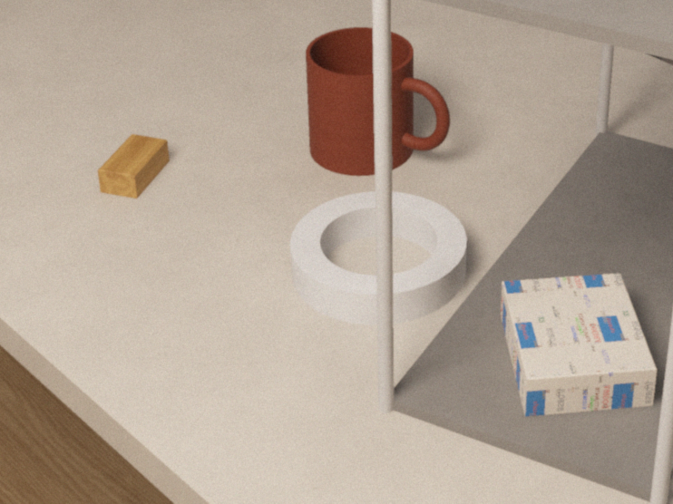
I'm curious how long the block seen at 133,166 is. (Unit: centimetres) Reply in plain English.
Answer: close to 5.4 centimetres
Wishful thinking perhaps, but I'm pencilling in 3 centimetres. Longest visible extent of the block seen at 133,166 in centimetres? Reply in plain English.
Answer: 5.4 centimetres, roughly.
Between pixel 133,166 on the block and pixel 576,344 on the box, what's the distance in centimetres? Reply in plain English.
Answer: Approximately 36.2 centimetres.
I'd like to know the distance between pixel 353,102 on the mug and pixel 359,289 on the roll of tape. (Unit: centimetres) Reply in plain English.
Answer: Somewhere around 17 centimetres.
